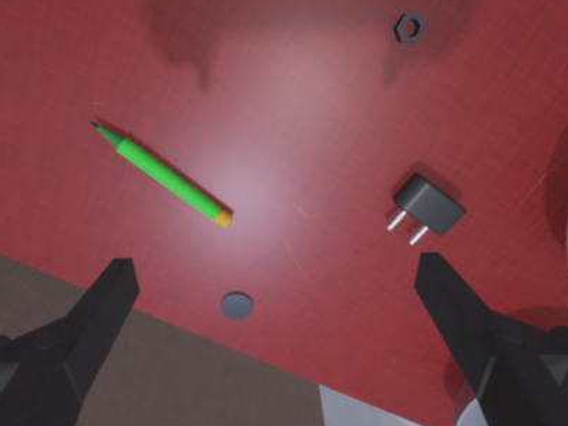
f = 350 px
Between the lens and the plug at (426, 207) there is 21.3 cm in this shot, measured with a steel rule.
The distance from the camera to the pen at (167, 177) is 20.7 cm.
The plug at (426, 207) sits 21.3 cm from the camera.
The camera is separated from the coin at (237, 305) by 25.8 cm.
